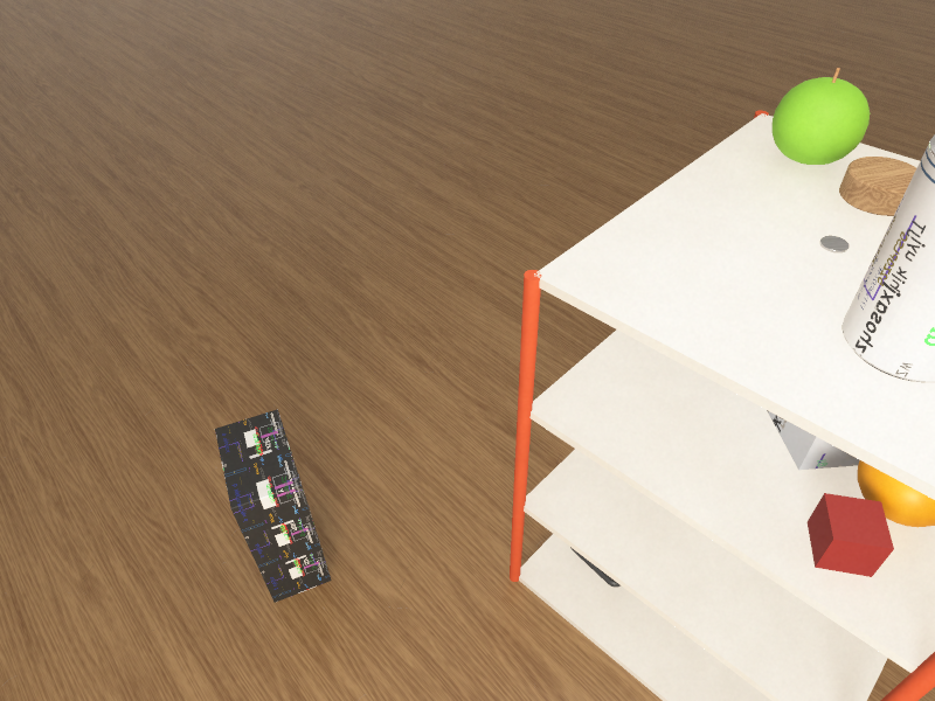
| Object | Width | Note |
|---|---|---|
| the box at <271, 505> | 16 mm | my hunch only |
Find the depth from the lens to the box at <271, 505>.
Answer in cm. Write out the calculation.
Real size ≈ 6.3 cm
Edges: (235, 518), (305, 496)
Size in the image = √((305 − 235)² + (518 − 496)²) = 73 px
Focal length ≈ 670 px
Depth = focal length × real size ÷ size in the image = 670 × 6.3 ÷ 73 = 57.8 cm
